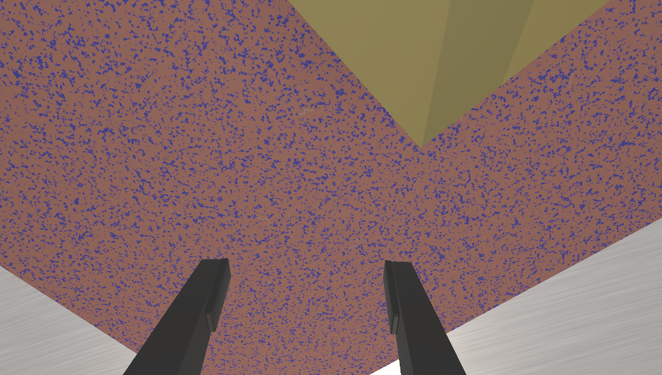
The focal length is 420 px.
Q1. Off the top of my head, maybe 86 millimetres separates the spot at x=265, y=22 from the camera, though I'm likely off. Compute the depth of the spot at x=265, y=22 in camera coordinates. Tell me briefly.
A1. It's 150 millimetres away.

